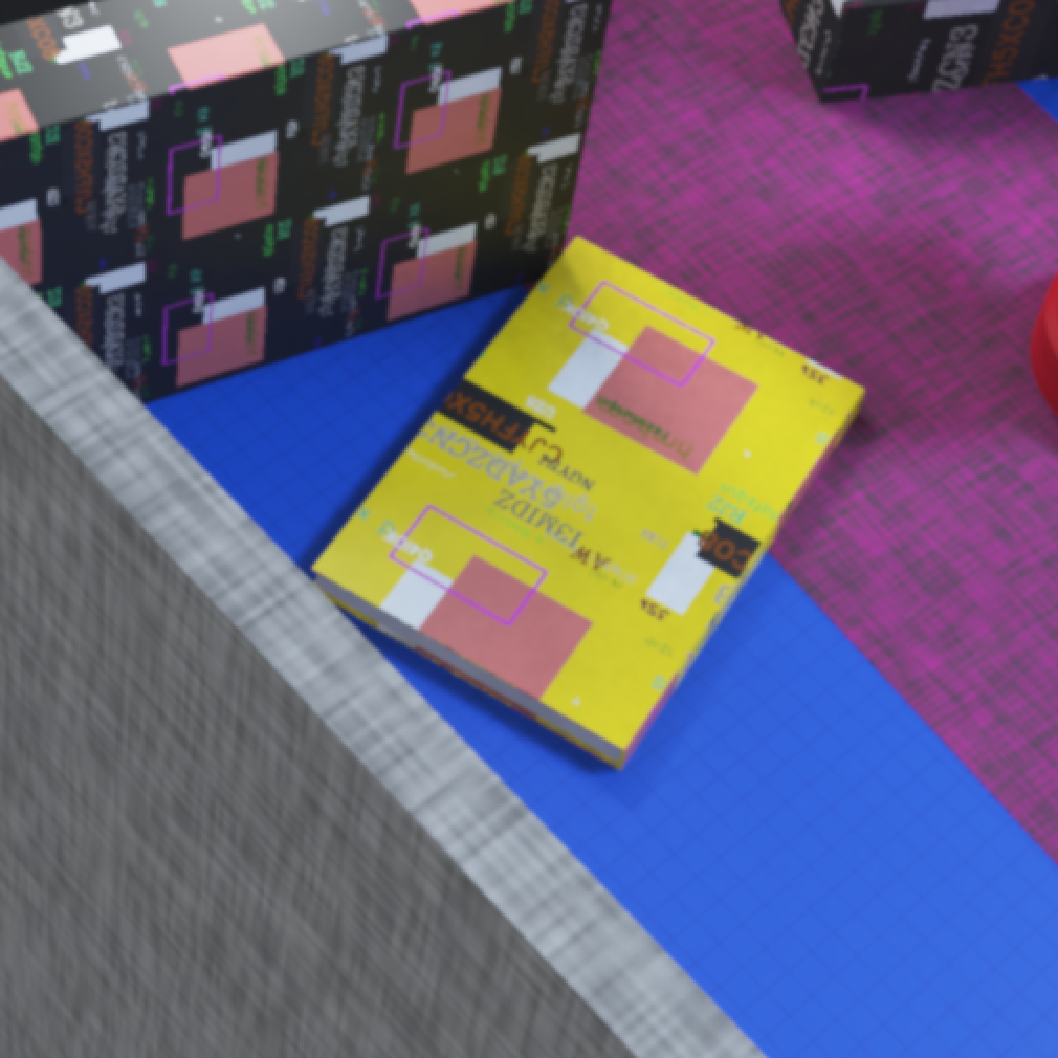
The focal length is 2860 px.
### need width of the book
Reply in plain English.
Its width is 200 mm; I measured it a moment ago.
200 mm wide.

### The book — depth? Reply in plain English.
The depth is 1608 mm.

